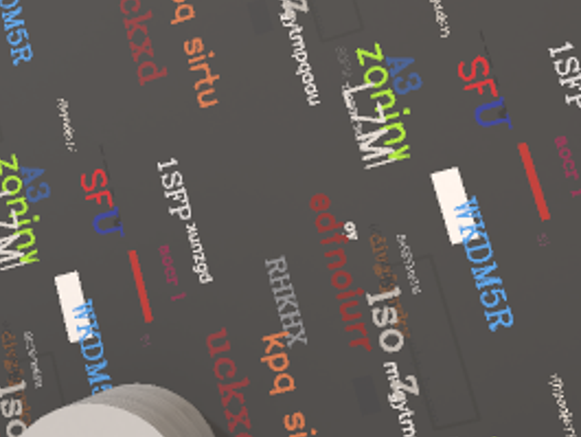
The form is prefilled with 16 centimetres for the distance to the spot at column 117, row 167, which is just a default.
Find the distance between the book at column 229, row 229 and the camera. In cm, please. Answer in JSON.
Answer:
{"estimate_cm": 14}
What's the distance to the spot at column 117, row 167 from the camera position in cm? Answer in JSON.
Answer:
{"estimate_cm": 14.2}
